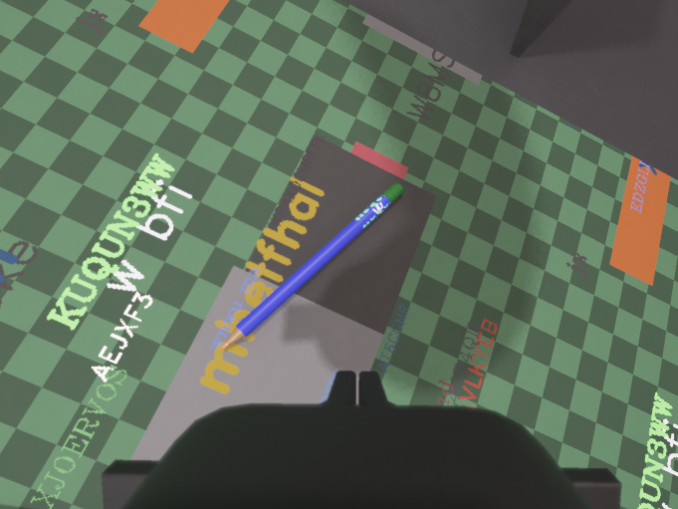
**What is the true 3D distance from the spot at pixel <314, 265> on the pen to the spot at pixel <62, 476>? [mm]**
136

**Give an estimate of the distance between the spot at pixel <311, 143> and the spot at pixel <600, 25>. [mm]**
1715

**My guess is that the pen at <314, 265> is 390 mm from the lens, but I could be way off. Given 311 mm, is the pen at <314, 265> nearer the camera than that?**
Yes

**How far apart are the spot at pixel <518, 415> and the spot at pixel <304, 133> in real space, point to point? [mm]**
189

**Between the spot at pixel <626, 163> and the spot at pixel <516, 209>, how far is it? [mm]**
95

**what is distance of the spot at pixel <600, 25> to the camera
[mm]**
1445

